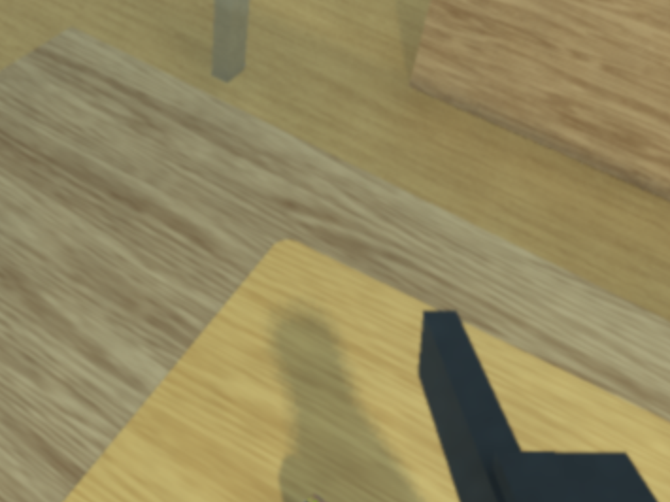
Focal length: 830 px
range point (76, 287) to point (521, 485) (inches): 17
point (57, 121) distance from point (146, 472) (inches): 11
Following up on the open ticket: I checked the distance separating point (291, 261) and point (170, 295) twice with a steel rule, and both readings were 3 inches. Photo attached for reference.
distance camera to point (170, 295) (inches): 18
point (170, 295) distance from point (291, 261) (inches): 3
